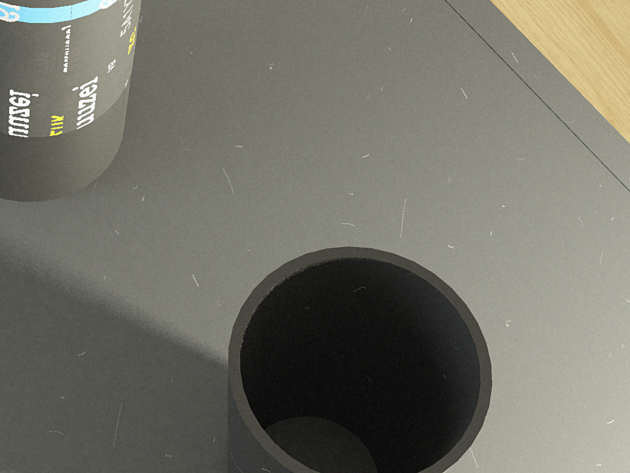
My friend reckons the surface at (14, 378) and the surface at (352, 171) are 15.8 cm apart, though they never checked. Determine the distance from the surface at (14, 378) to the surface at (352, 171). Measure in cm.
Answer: around 12.7cm
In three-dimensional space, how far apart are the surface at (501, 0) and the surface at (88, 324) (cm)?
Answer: around 143.2cm
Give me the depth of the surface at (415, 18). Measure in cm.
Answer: around 64.4cm
